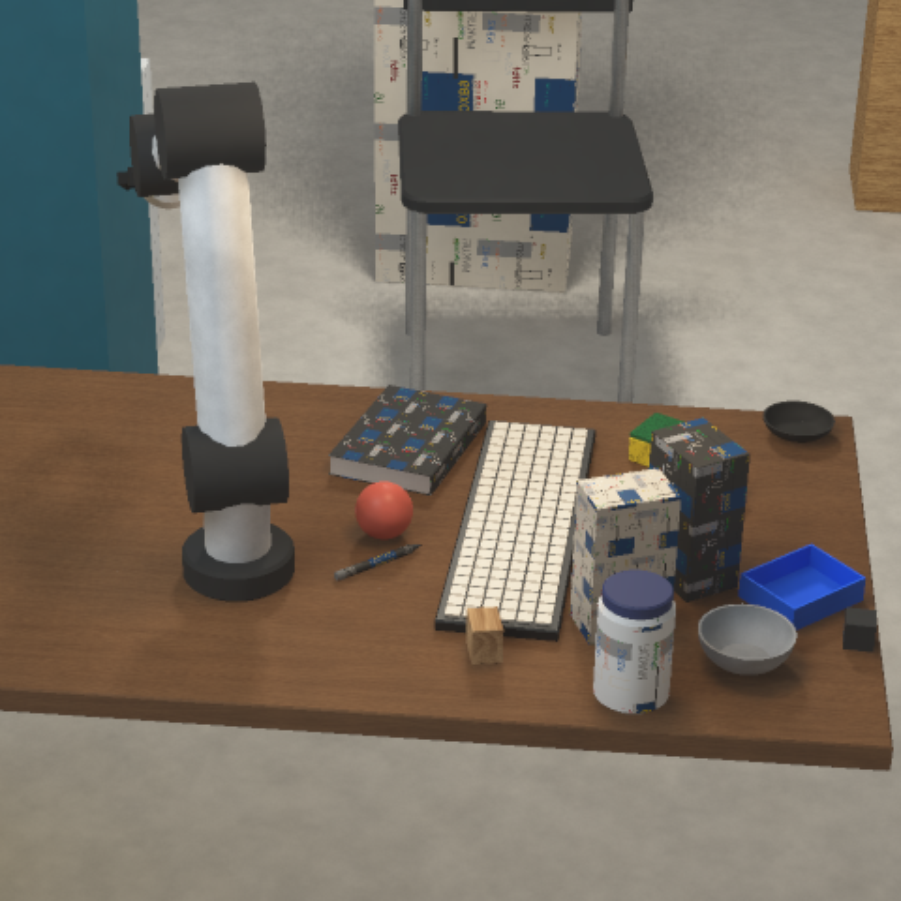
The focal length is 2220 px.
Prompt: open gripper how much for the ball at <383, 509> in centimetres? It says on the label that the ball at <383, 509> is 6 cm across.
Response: 6 cm wide.

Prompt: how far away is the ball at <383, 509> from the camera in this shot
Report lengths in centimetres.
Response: It's 236 cm away.

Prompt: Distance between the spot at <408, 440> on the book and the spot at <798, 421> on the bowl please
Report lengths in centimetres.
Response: 47 cm

